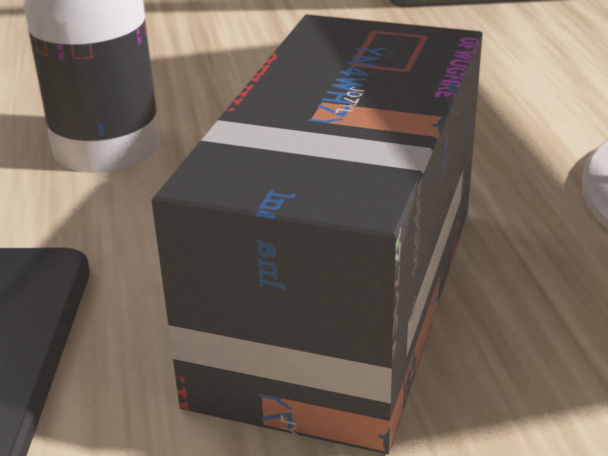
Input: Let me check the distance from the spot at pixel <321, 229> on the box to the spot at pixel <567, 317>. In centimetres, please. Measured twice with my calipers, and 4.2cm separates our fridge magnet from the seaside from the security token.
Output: 12.1cm.
